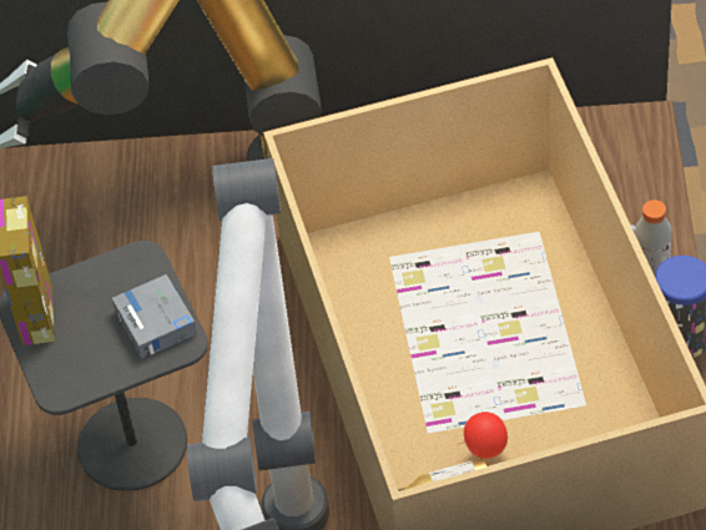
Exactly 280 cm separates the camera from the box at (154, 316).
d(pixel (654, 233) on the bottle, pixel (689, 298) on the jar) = 13 cm
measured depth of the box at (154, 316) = 280 cm
